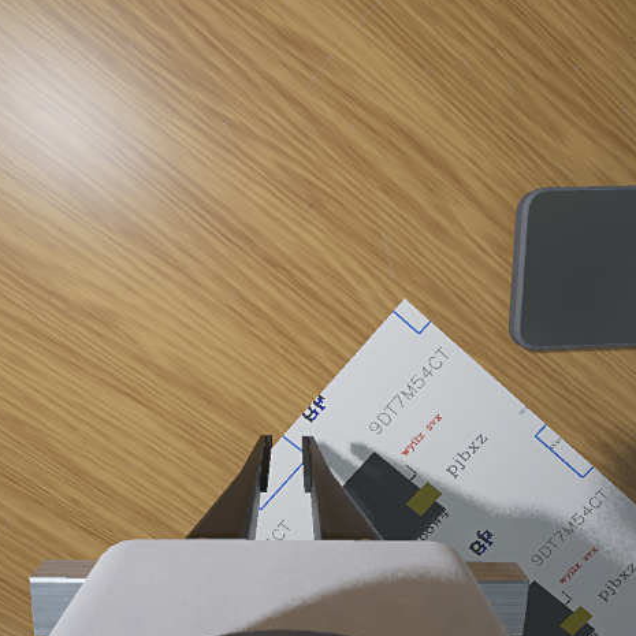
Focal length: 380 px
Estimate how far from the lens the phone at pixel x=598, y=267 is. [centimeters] The phone at pixel x=598, y=267 has a depth from the camera of 18.6 cm.
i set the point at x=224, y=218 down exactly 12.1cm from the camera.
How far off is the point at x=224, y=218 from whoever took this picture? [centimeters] Seen from the camera, the point at x=224, y=218 lies at a depth of 12.1 cm.
